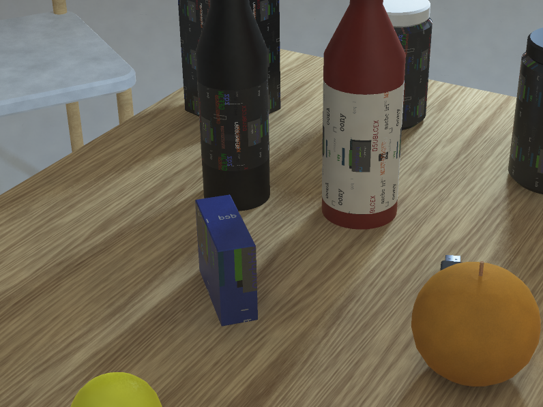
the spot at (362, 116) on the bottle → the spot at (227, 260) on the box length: 17.5 cm
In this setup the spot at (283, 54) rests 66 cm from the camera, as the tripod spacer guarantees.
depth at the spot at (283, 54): 66 cm
